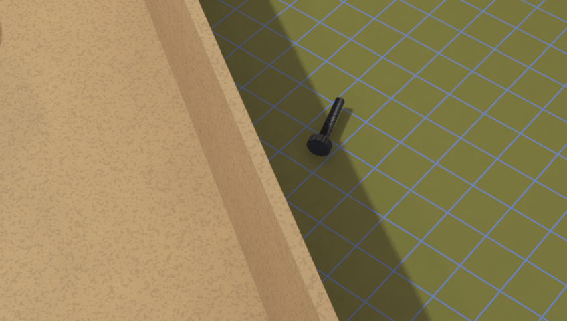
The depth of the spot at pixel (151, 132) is 16.8 inches.
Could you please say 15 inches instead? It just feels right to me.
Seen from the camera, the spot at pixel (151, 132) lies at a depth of 16.8 inches.
